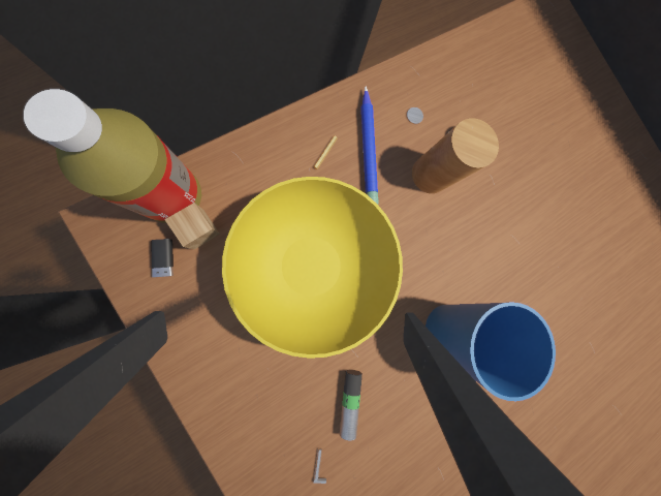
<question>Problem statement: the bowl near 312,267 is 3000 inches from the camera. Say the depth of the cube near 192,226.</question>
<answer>10.5 inches</answer>
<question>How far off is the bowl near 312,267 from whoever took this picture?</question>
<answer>It looks closer to 12.1 inches, so I'd double-check that 3000 inches.</answer>
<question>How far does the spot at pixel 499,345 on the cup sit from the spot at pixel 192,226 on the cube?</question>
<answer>13.2 inches</answer>
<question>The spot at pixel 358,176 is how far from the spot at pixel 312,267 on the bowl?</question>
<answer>4.9 inches</answer>
